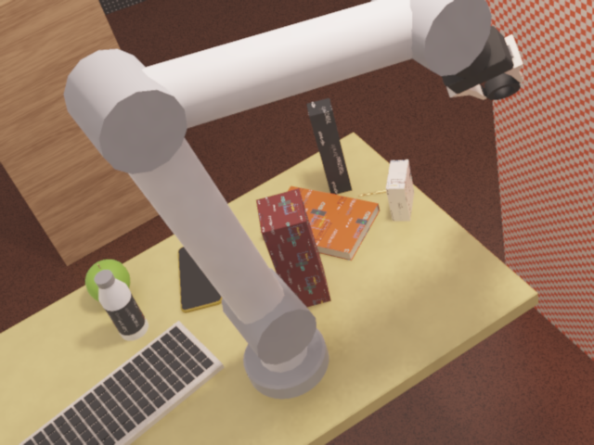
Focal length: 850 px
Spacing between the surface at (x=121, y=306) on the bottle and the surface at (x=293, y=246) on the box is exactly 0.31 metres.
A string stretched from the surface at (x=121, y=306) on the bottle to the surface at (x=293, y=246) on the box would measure 0.31 metres.
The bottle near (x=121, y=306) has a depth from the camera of 1.39 metres.
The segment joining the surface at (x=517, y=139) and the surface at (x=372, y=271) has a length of 0.62 metres.
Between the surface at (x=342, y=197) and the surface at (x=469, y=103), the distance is 1.45 metres.
